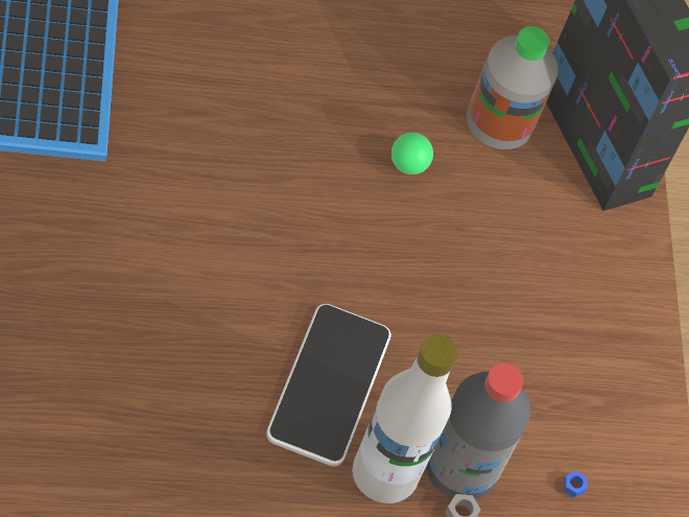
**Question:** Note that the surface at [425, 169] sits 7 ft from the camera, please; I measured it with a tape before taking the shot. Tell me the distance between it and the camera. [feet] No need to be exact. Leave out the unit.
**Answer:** 7

